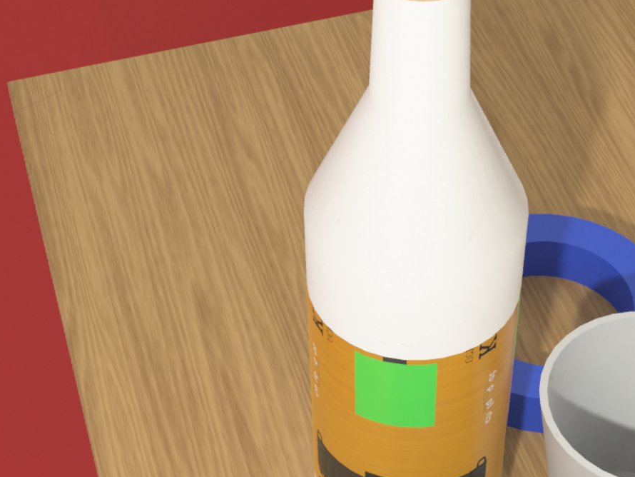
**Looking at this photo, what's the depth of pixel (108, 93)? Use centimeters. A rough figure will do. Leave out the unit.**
87

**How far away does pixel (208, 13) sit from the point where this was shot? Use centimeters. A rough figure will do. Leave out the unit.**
205

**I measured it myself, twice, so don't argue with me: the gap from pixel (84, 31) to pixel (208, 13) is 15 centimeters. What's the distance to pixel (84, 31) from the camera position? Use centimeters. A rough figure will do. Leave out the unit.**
190

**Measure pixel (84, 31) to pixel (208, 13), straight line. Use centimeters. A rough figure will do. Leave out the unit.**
15

